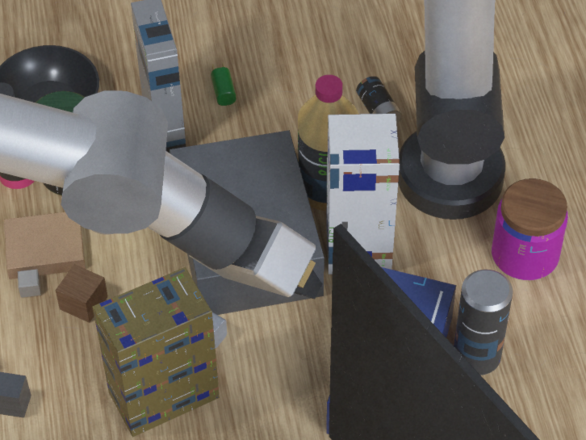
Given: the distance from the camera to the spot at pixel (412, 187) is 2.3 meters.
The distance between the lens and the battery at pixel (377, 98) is 2.4 meters.
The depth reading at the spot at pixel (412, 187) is 2.3 meters.
